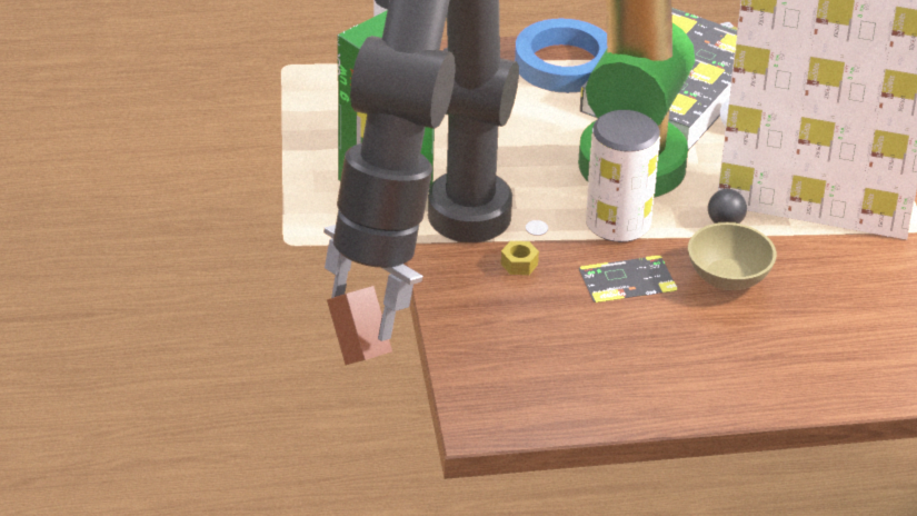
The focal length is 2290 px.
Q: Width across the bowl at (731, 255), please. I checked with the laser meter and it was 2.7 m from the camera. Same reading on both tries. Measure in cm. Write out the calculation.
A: Distance from the camera ≈ 270.0 cm (from the question)
Opposite edges: (689, 256), (775, 256)
Size in pixels = 775 − 689 = 86 px
Actual size = distance from the camera × size in pixels ÷ focal length = 270.0 × 86 ÷ 2290 = 10.1 cm
